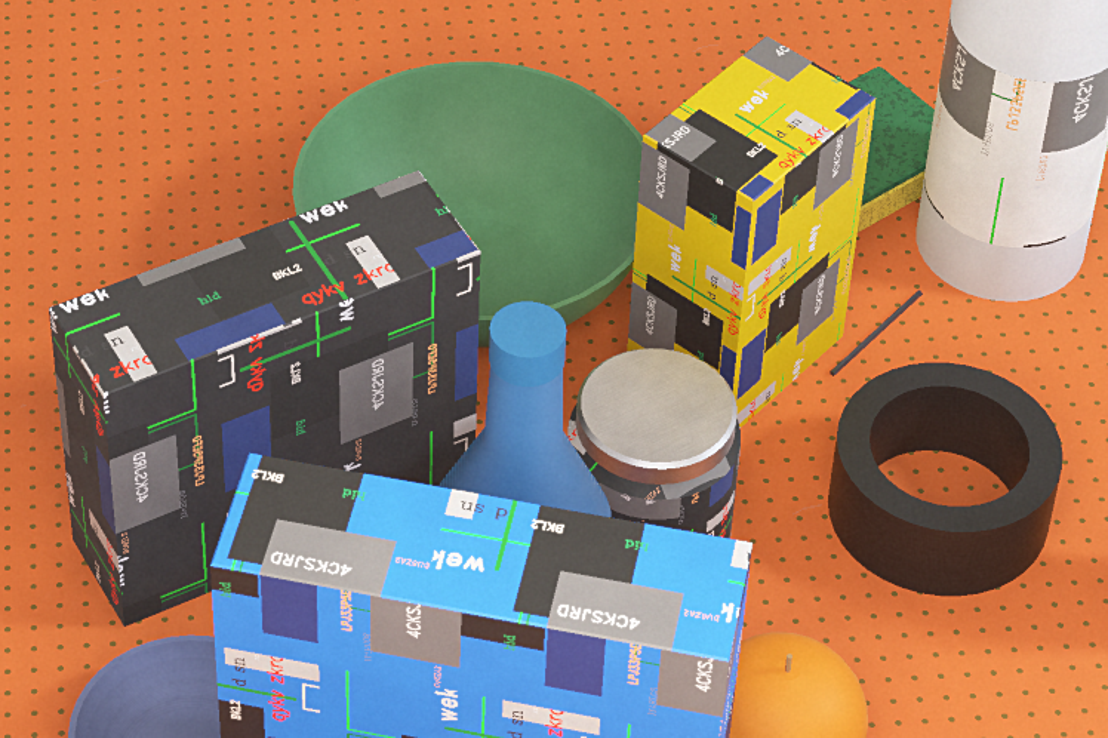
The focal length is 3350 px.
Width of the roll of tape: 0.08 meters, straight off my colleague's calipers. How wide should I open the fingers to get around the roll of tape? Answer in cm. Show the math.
Physical size = 8.0 cm (your figure)
Answer: 8.0 cm
